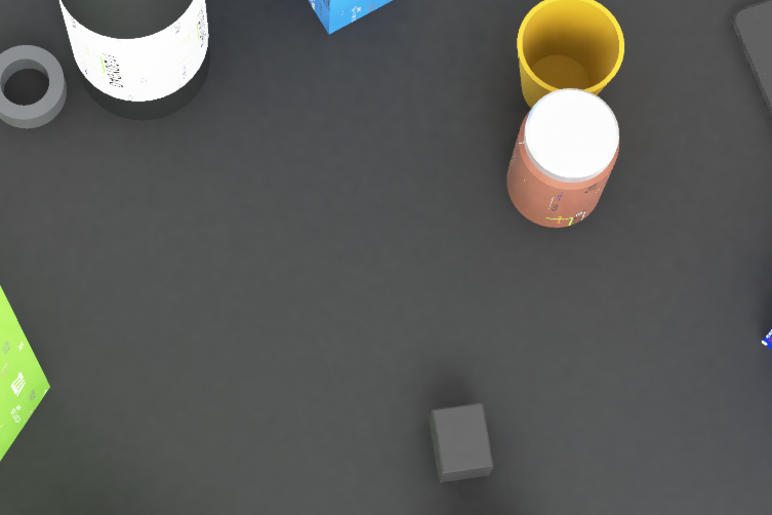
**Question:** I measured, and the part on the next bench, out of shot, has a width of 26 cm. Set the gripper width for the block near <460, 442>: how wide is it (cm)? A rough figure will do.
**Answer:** 3 cm

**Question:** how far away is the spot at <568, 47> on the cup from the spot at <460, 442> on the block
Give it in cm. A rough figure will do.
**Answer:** 27 cm

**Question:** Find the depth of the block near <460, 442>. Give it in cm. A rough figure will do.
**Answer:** 144 cm

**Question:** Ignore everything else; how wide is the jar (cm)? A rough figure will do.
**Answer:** 6 cm

